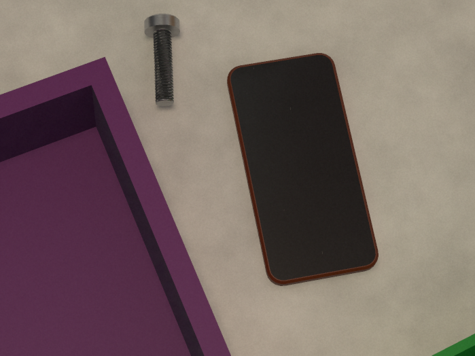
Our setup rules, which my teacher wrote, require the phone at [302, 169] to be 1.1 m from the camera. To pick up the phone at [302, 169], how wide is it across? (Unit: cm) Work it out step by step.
Distance from the camera: about 93.4 cm
Edge pixels: (246, 179), (356, 157)
Span in pixels = sqrt((356 - 246)^2 + (179 - 157)^2) = 112 px
Focal length: about 1490 px
Real span = distance from the camera * span in pixels / focal length = 93.4 * 112 / 1490 = 7.0 cm
